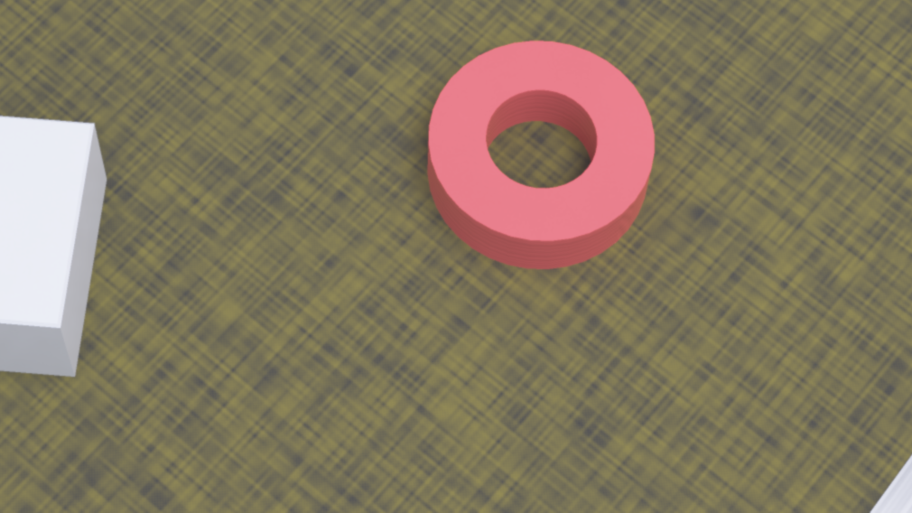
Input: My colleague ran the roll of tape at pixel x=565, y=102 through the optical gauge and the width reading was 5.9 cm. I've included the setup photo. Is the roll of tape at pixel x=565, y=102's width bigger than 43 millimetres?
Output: Yes.
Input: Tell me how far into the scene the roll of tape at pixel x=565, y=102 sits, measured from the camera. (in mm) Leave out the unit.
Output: 636
